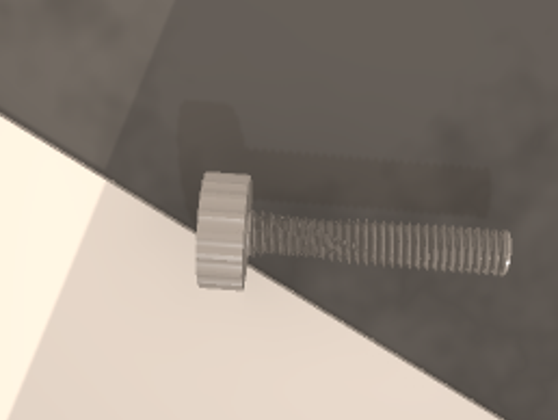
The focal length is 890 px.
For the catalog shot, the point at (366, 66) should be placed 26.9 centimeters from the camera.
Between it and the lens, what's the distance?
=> About 22.8 centimeters
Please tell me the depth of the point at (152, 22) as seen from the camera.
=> About 22.7 centimeters
